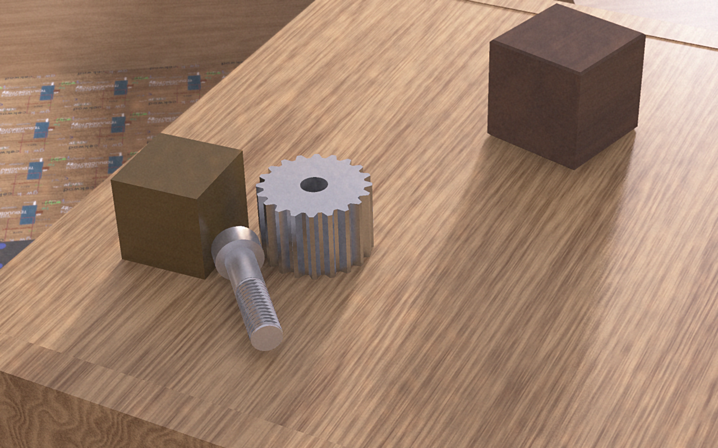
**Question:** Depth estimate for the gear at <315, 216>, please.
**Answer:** 17.8 inches.

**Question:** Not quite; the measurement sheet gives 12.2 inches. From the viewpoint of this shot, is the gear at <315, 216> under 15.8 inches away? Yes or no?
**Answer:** Yes.

